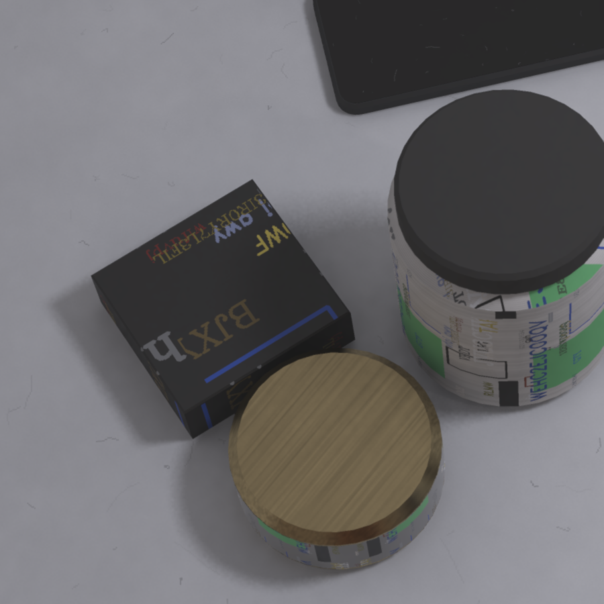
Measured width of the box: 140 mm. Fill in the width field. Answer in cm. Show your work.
Actual size ≈ 14.0 cm (from the question)
Answer: 14.0 cm
